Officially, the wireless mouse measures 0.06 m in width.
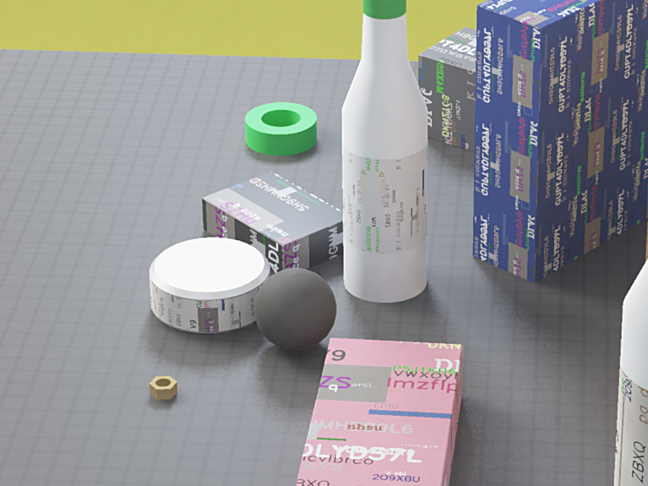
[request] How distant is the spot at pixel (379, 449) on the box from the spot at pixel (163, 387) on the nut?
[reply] It comes to 0.19 m.
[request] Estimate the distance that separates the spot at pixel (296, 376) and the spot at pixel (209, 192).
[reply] That's roughly 0.28 m.
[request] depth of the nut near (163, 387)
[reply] Estimated at 1.7 m.
